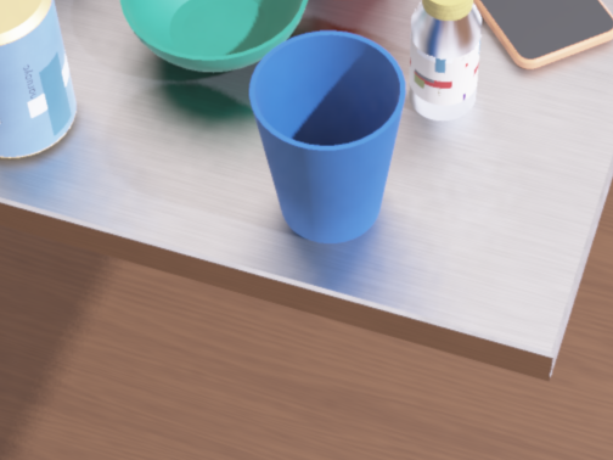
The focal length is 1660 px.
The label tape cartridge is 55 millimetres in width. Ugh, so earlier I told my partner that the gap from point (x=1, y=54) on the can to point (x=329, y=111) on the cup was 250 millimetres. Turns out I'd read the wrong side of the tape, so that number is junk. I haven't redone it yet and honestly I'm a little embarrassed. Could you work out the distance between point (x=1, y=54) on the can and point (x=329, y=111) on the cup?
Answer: About 194 millimetres
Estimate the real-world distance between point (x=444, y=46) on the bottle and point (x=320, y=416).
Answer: About 743 millimetres
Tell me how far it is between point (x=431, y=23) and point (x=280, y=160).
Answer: About 133 millimetres
